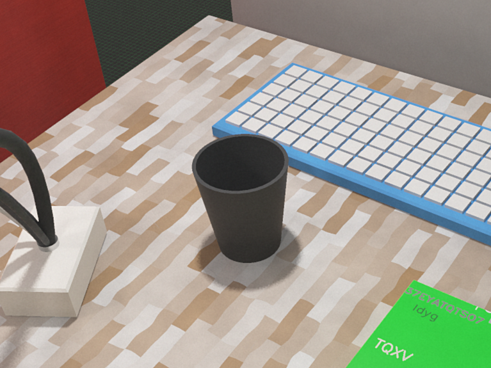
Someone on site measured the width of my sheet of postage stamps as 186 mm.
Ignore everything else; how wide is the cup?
Close to 63 mm.
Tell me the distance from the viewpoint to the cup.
The camera is 599 mm from the cup.
